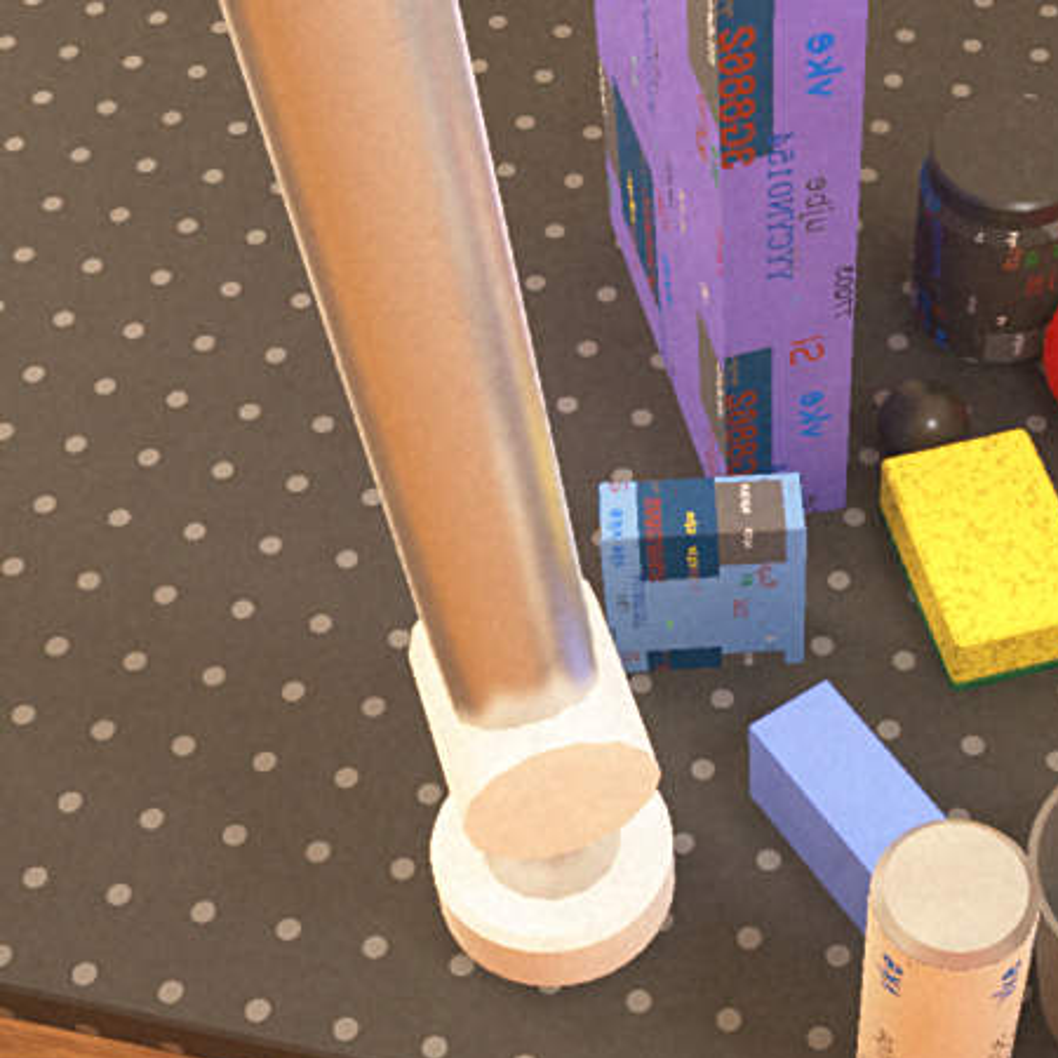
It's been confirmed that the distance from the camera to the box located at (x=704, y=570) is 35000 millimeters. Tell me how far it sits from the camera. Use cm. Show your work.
35000 millimeters can't be right, so I'll go by the picture.
Physical span: about 7.6 cm
Edge pixels: (604, 578), (804, 567)
Span in pixels = sqrt((804 - 604)^2 + (578 - 567)^2) = 200 px
Focal length: about 2320 px
Depth = focal length * physical span / span in pixels = 2320 * 7.6 / 200 = 88.2 cm
